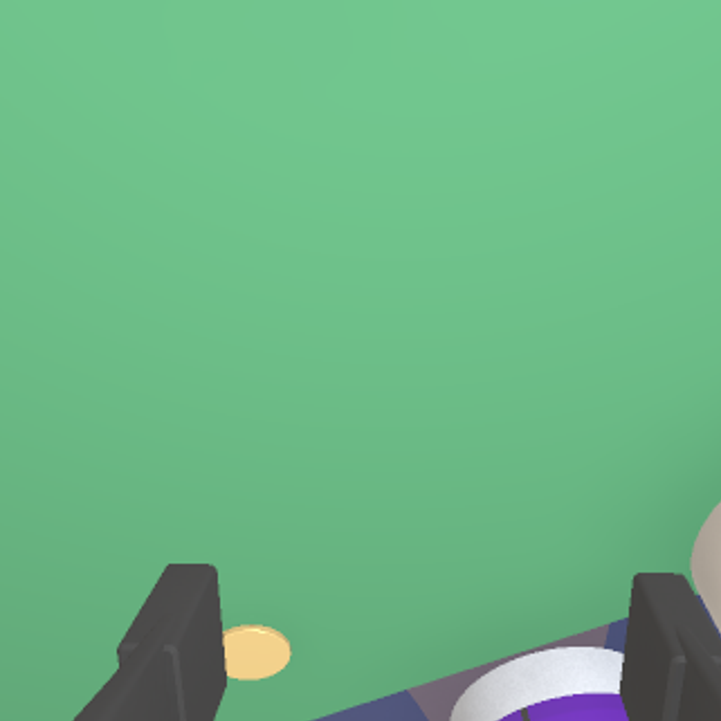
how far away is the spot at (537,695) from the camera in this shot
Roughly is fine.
around 8 inches
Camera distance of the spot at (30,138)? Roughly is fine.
around 5 inches
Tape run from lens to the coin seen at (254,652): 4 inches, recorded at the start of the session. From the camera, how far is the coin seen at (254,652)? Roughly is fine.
4 inches
